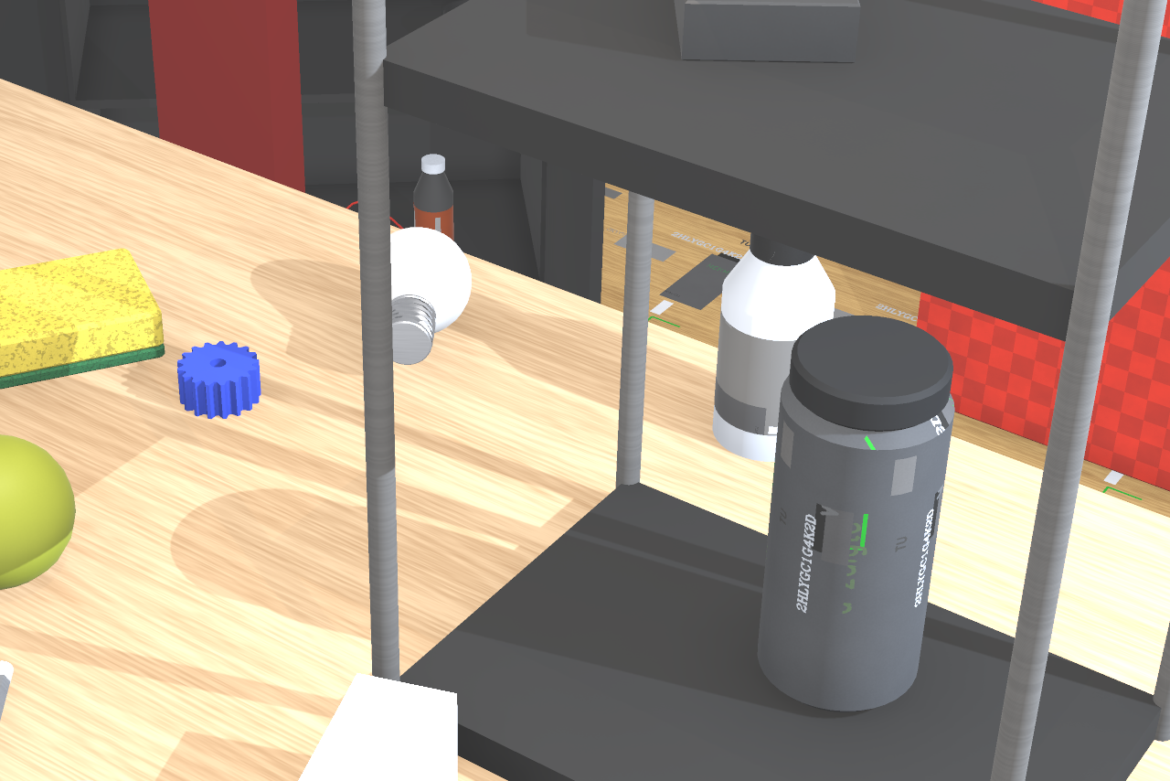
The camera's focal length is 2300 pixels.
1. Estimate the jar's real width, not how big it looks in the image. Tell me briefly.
Maybe 6.4 cm.
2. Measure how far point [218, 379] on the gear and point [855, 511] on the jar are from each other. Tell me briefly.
Roughly 36.8 cm.
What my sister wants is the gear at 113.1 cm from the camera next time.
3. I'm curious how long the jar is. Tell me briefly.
15.8 cm or so.
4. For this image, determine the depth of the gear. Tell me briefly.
Estimated at 108.9 cm.
